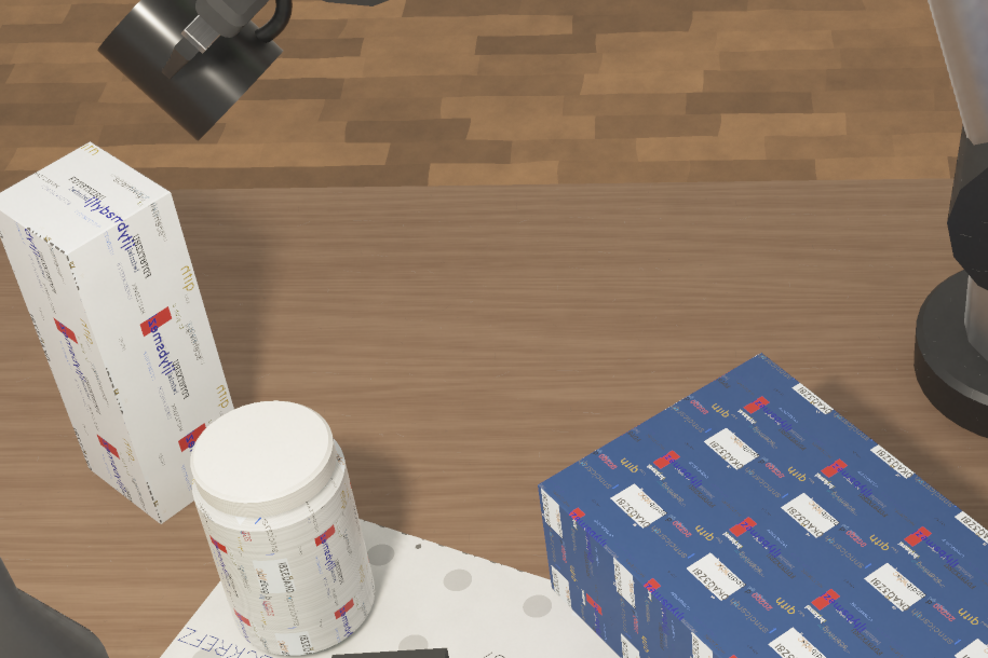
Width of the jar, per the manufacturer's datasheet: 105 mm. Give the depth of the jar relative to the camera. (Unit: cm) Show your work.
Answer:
Actual size ~ 10.5 cm, as given
Opposite edges: (210, 546), (356, 509)
Size in pixels = sqrt((356 - 210)**2 + (546 - 509)**2) = 151 px
Focal length ~ 1830 px
Depth = focal length * actual size / size in pixels = 1830 * 10.5 / 151 = 127.3 cm
